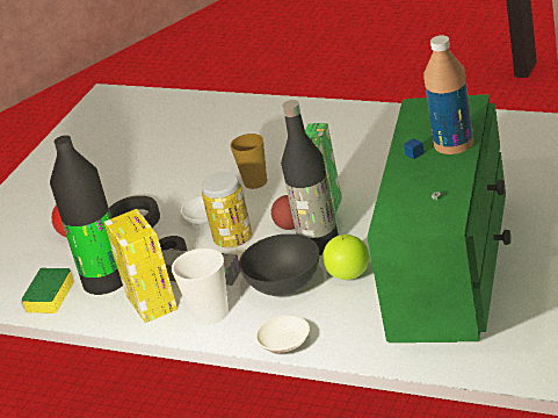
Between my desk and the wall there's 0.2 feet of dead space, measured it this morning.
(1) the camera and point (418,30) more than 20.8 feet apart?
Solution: no
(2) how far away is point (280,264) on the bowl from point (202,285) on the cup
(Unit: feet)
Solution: 0.7 feet
